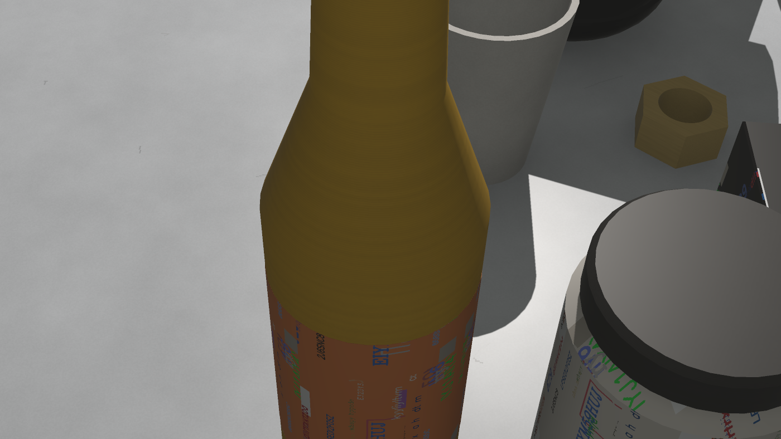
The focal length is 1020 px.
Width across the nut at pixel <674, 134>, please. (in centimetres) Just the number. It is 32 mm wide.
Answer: 3.2
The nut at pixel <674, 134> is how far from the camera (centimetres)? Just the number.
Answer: 36
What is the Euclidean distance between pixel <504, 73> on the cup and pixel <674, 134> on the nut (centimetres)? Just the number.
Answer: 8
